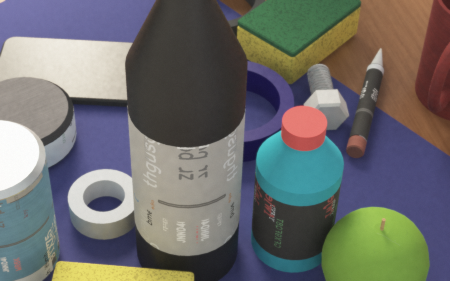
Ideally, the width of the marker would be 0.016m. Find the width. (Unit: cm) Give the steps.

Distance ≈ 85.1 cm
Edges: (359, 101), (375, 105)
Span in the image = √((375 - 359)² + (105 - 101)²) = 16 px
Focal length ≈ 1010 px
Physical span = distance · span in the image / focal length = 85.1 · 16 / 1010 = 1.3 cm
